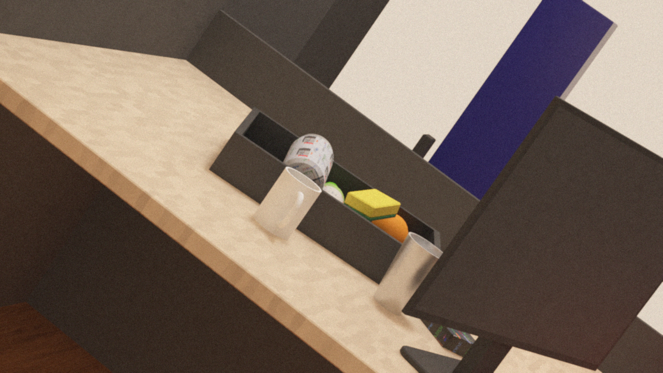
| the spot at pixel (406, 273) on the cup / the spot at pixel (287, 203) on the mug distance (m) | 0.2 |
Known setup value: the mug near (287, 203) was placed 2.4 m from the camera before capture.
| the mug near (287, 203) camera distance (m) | 2.4 |
